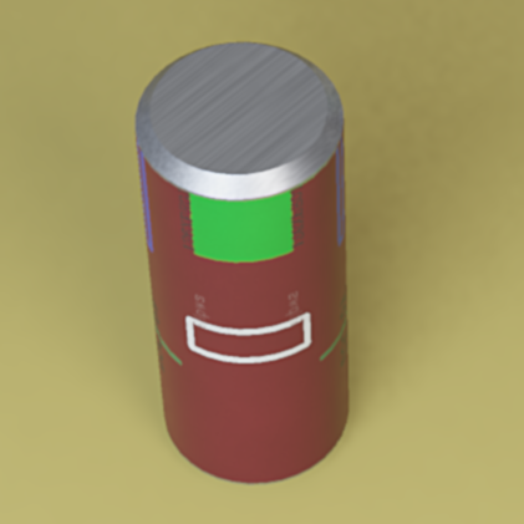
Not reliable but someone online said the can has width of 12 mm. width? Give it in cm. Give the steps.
Distance from the camera ≈ 77.8 cm
Edge pixels: (148, 265), (345, 262)
Apparent size = √((345 - 148)² + (265 - 262)²) = 197 px
Focal length ≈ 2950 px
Physical size = distance from the camera · apparent size / focal length = 77.8 · 197 / 2950 = 5.2 cm
